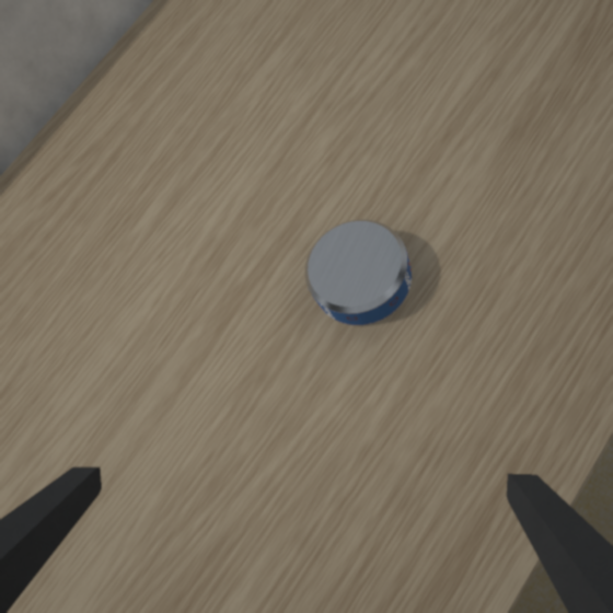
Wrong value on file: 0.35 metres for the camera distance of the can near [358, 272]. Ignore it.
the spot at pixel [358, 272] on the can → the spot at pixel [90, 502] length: 0.313 metres.
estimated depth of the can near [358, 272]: 0.421 metres.
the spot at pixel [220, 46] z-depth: 0.638 metres.
